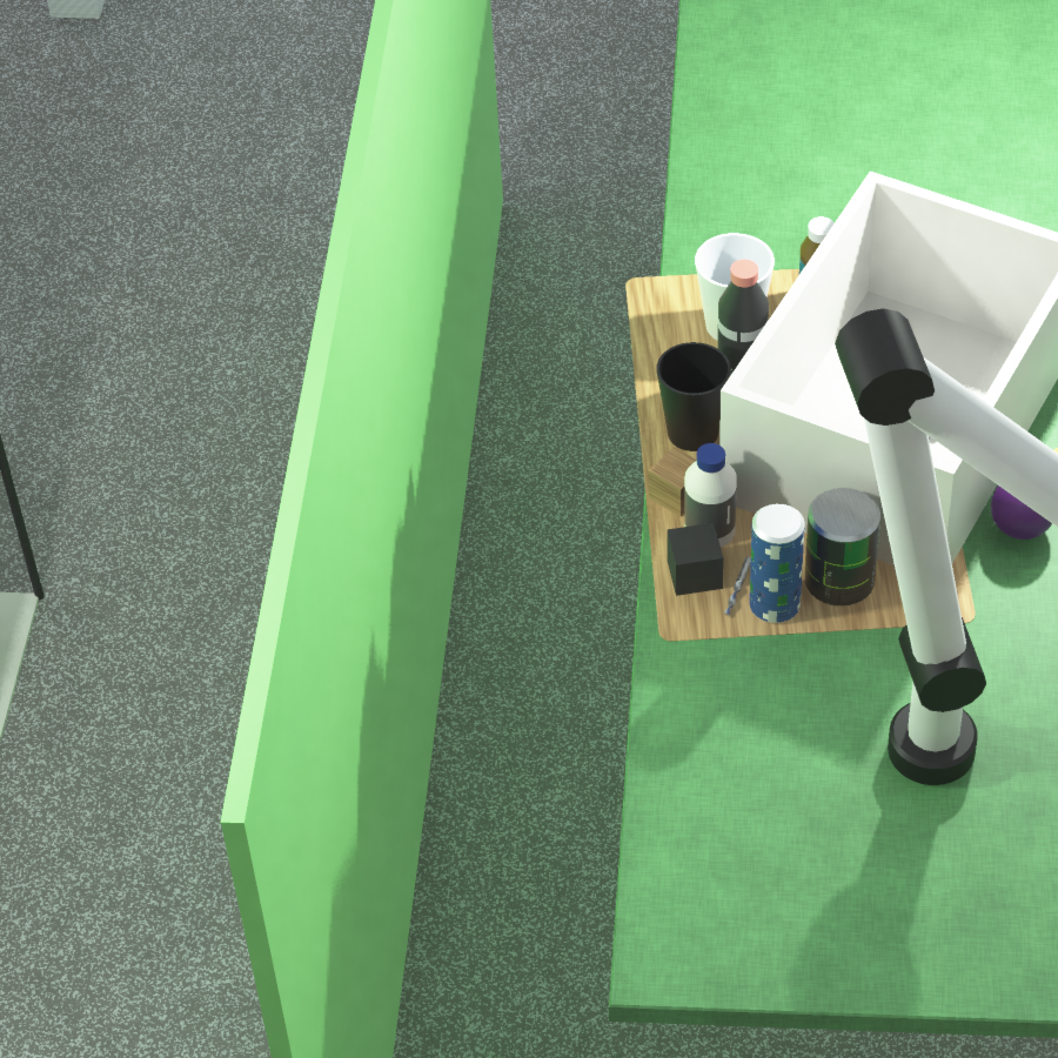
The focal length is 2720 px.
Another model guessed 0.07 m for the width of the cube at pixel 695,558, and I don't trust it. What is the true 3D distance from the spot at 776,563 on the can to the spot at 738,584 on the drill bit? 0.11 m
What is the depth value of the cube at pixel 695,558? 2.81 m
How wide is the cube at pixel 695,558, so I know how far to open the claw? 0.06 m
